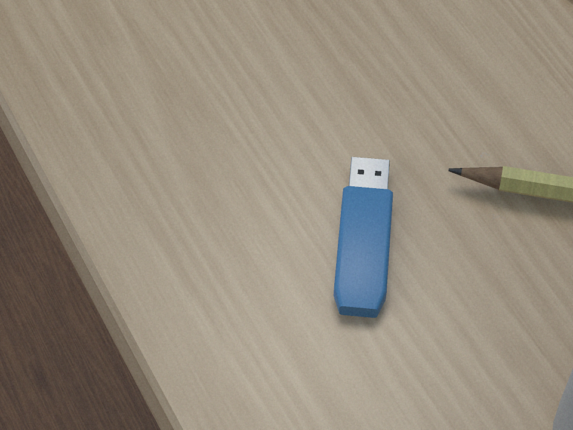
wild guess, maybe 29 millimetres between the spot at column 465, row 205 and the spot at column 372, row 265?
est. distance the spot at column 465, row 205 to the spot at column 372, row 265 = 40 millimetres
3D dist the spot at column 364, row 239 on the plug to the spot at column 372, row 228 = 5 millimetres
